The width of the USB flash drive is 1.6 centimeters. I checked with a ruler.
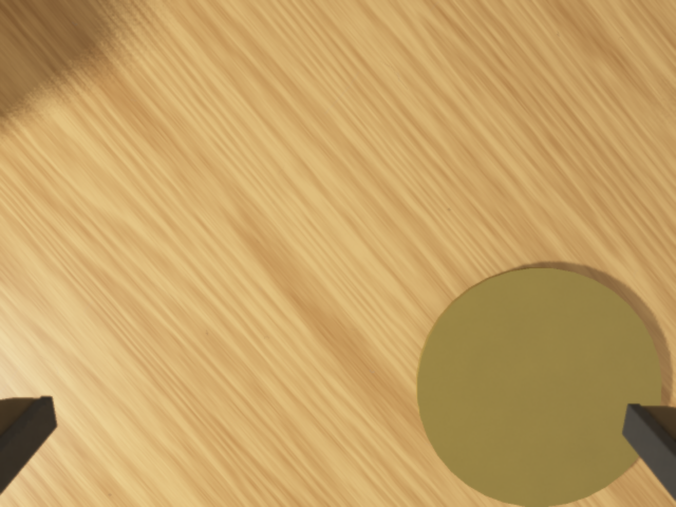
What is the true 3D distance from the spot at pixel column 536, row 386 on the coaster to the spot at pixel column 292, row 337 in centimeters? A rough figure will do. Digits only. 10
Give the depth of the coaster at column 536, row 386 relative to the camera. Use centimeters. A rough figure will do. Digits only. 21
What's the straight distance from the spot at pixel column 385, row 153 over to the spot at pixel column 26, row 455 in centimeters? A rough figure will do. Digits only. 16
